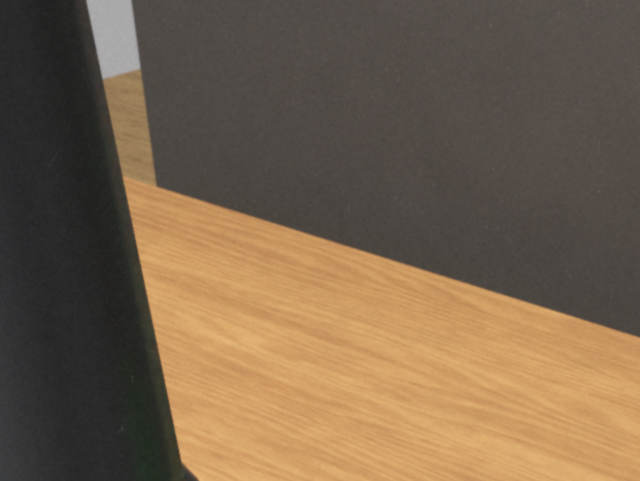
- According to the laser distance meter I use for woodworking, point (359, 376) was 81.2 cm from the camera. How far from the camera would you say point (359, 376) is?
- 81.2 cm.
